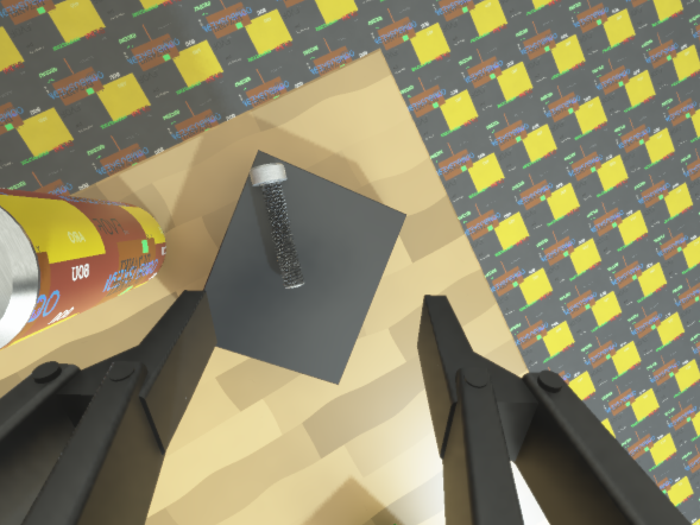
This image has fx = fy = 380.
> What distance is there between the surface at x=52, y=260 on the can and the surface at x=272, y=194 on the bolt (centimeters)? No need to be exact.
About 10 cm, straight-line.
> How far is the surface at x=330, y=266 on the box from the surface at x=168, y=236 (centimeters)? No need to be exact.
That's roughly 11 cm.
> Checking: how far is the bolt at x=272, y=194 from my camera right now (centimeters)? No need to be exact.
20 cm.
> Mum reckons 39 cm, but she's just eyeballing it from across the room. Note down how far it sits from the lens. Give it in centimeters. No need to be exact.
20 cm.
